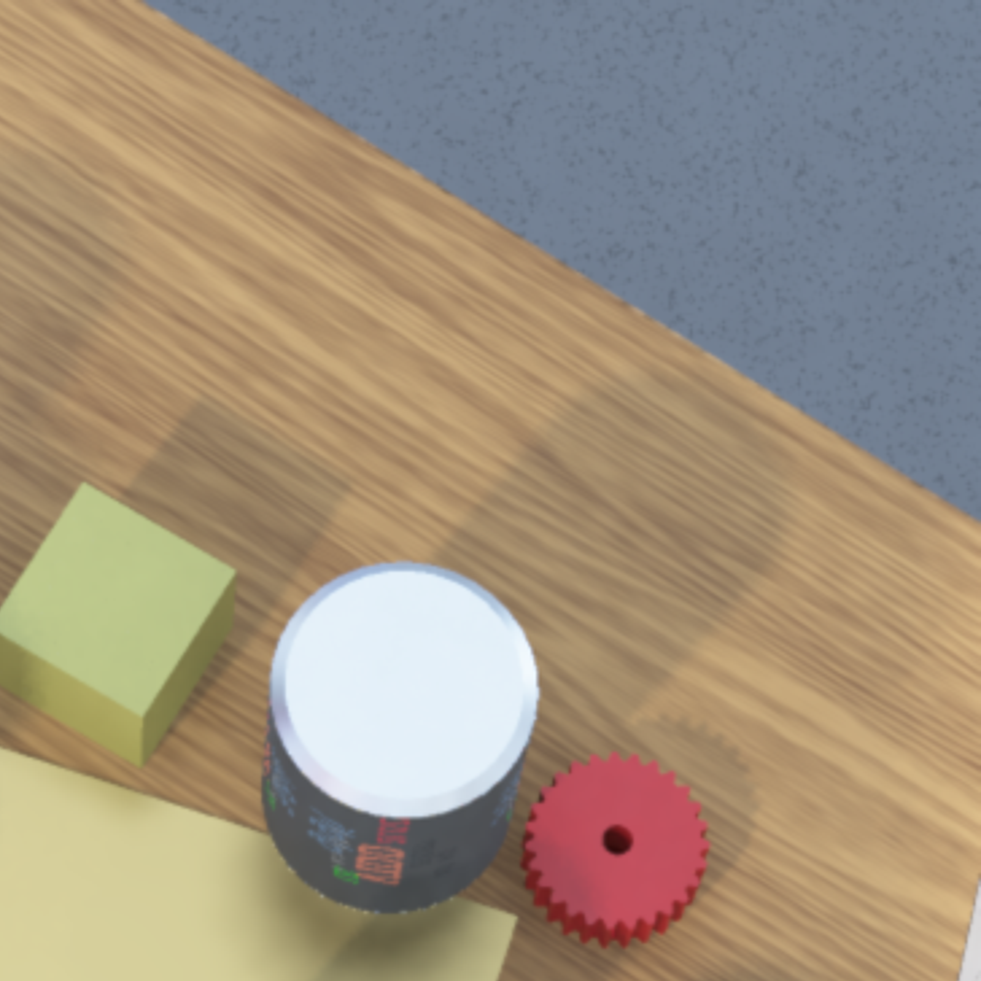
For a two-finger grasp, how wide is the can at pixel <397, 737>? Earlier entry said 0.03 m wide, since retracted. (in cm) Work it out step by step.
Distance ~ 156.2 cm
Edges: (268, 727), (526, 749)
Size in the image = sqrt((526 - 268)**2 + (749 - 727)**2) = 259 px
Focal length ~ 5670 px
Real size = distance * size in the image / focal length = 156.2 * 259 / 5670 = 7.1 cm
